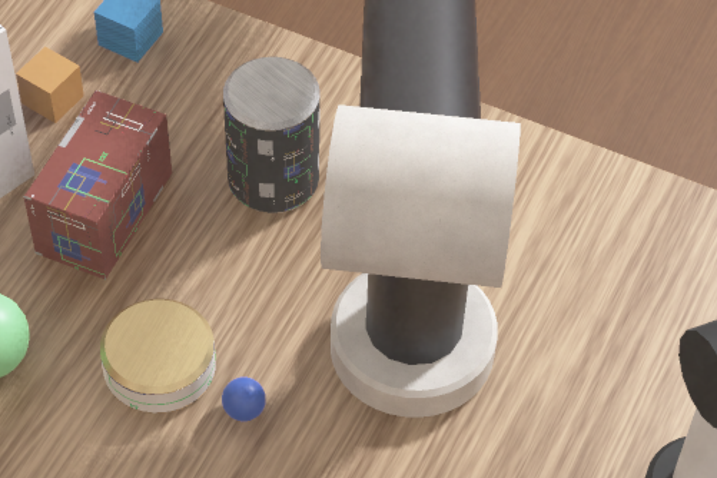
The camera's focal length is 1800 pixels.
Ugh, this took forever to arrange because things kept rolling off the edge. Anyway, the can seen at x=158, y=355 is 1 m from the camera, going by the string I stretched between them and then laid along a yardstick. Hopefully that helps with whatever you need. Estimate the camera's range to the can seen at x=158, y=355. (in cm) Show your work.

Depth = 100.0 cm (from the question)
There's nothing to calculate: the depth is 100.0 cm.
